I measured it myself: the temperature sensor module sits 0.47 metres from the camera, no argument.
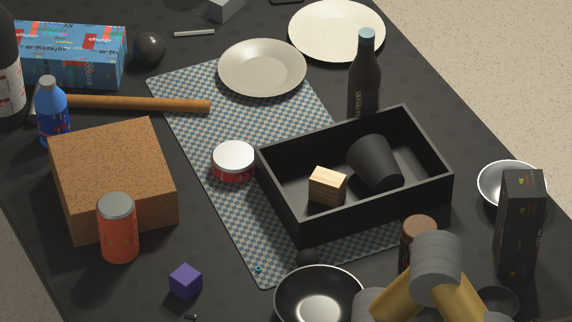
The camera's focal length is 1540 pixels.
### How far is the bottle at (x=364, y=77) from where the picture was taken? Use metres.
2.79

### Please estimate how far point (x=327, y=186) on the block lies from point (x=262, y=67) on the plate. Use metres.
0.39

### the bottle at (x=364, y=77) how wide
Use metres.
0.06

